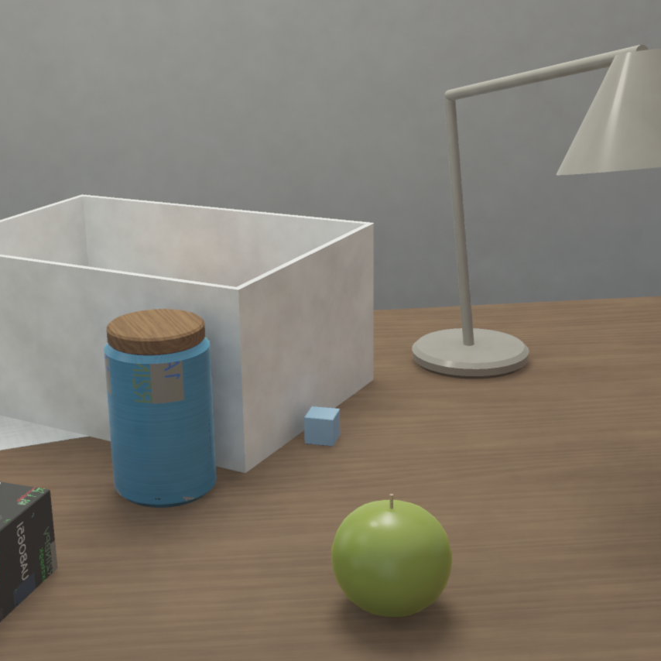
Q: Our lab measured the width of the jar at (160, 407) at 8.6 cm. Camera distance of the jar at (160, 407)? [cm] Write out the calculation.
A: Physical span = 8.6 cm (given)
Edges: (108, 412), (212, 404)
Span in pixels = √((212 − 108)² + (412 − 404)²) = 104 px
Focal length ≈ 1180 px
Distance = focal length × physical span ÷ span in pixels = 1180 × 8.6 ÷ 104 = 97.6 cm
